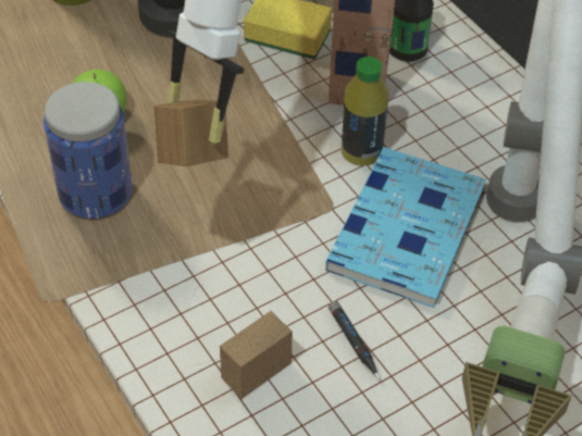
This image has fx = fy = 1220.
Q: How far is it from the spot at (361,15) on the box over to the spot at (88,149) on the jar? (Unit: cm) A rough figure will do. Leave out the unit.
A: 37
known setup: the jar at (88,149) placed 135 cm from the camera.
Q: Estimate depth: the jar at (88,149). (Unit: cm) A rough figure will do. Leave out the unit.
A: 135
